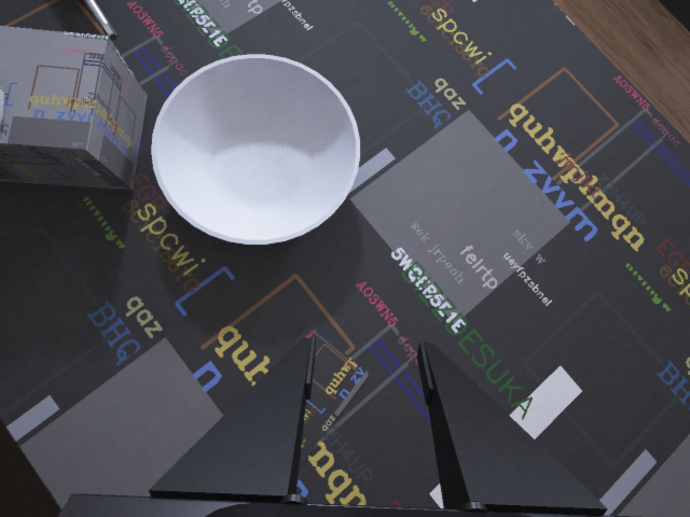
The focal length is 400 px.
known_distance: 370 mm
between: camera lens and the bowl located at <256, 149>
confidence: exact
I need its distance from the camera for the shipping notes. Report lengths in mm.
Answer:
370 mm
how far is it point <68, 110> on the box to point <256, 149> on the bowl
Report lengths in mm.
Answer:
142 mm
